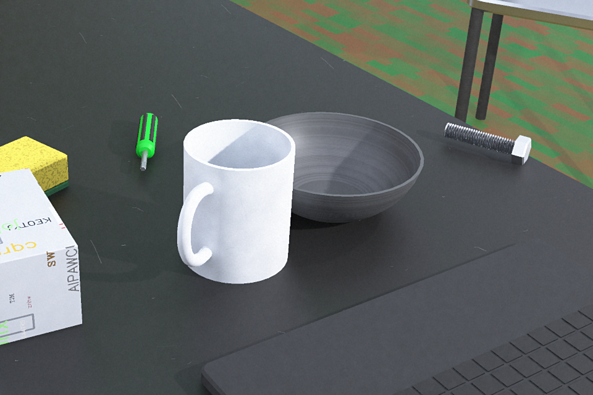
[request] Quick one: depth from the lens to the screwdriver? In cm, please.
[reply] 97.1cm
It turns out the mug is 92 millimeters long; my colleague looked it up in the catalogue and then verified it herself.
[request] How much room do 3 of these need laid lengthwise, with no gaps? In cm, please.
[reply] 27.6cm
